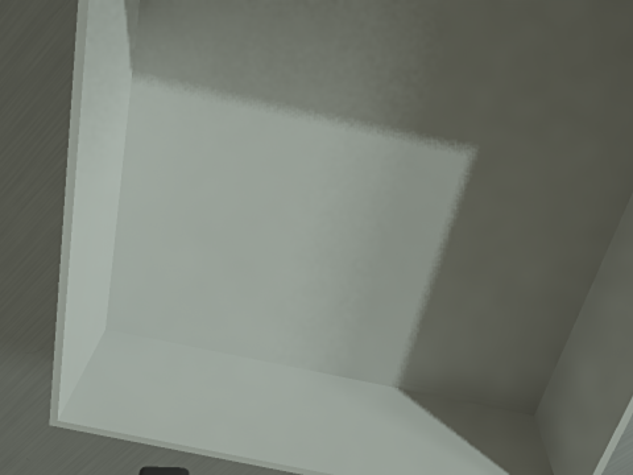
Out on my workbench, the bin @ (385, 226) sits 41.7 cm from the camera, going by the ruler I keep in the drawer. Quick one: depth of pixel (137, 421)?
39.2 cm.
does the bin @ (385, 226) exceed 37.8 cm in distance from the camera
Yes.
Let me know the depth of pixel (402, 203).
41.1 cm.
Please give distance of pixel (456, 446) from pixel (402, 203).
14.2 cm.
